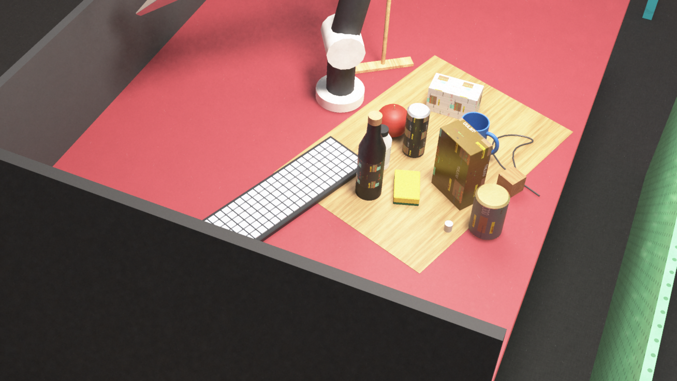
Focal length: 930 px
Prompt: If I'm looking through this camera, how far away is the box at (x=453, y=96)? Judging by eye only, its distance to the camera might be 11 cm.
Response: The box at (x=453, y=96) is at a depth of 225 cm.

